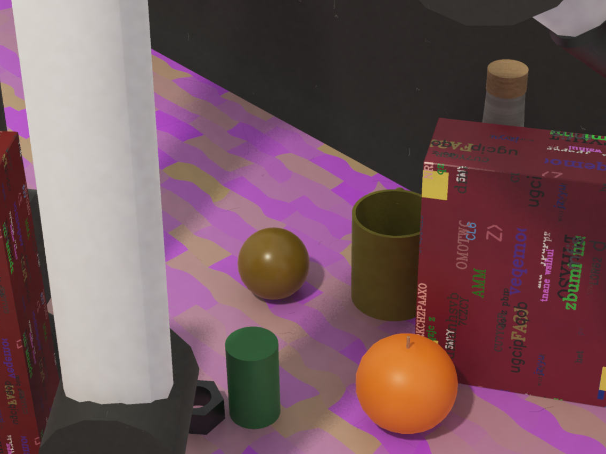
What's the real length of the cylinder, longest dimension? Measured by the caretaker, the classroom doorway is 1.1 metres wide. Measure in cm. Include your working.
Depth ≈ 95.3 cm
Opposite edges: (250, 327), (254, 428)
Size in pixels = √((254 − 250)² + (428 − 327)²) = 101 px
Focal length ≈ 1260 px
True size = depth × size in pixels / focal length = 95.3 × 101 / 1260 = 7.6 cm
